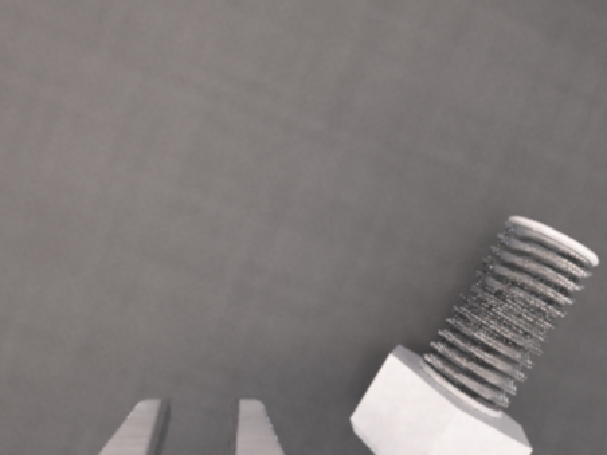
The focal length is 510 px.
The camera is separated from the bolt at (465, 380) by 4.3 in.
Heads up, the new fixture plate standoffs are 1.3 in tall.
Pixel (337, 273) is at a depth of 4.8 in.
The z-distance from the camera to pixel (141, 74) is 4.2 in.
